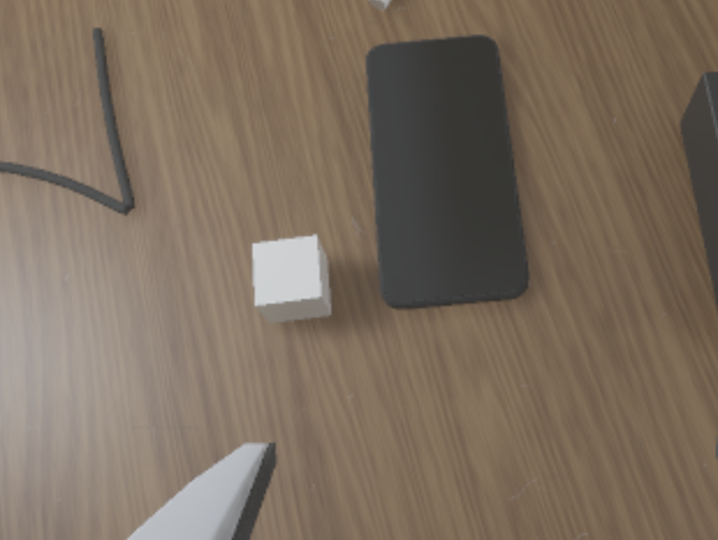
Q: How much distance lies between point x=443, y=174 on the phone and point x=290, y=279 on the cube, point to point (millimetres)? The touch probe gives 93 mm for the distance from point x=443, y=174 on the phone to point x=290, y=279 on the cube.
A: 93
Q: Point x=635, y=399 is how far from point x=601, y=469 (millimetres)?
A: 35
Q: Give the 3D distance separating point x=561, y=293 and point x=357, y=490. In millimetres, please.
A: 129
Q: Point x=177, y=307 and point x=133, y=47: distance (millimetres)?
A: 154
